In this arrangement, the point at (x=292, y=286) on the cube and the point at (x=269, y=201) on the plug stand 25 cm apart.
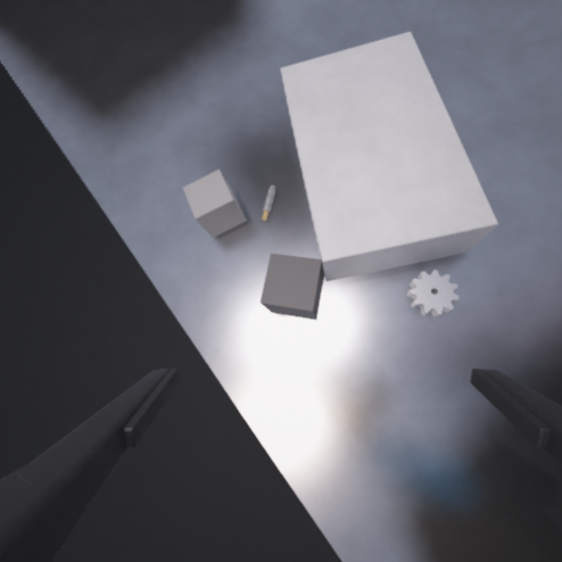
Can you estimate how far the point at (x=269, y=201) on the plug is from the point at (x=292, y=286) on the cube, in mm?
250 mm
